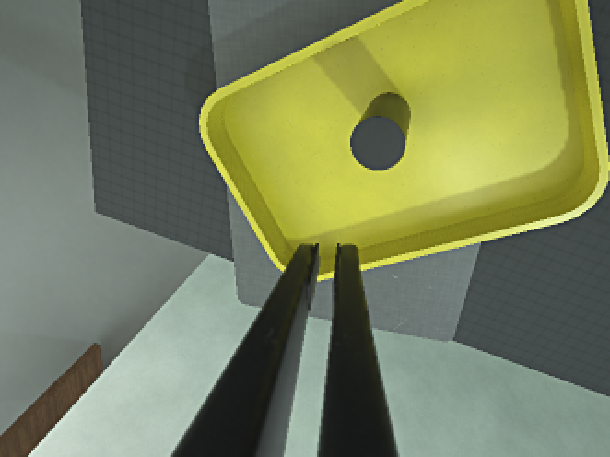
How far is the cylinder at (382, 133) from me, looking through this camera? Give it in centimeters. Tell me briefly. Maybe 24.1cm.
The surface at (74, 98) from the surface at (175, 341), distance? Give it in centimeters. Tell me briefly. It's about 94.7cm.
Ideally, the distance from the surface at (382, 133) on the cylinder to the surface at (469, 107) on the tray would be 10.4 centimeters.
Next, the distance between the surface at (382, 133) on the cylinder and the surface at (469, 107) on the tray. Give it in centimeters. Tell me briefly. 10.2cm or so.
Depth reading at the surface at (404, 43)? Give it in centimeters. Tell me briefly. The camera is 28.2cm from the surface at (404, 43).
